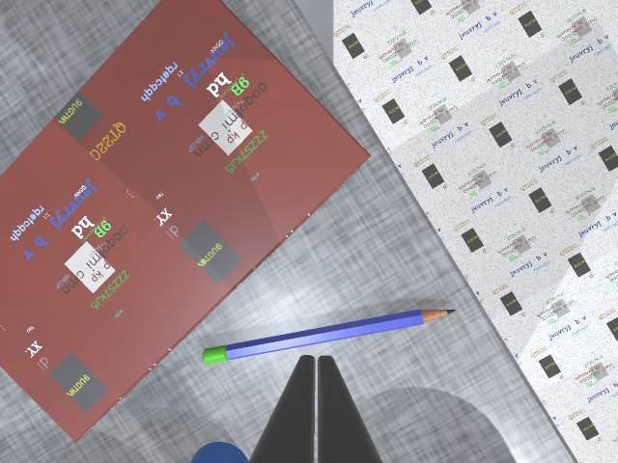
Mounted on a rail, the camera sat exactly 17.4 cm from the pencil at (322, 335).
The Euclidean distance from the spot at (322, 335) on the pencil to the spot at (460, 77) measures 105.8 cm.
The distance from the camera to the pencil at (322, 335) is 17.4 cm.
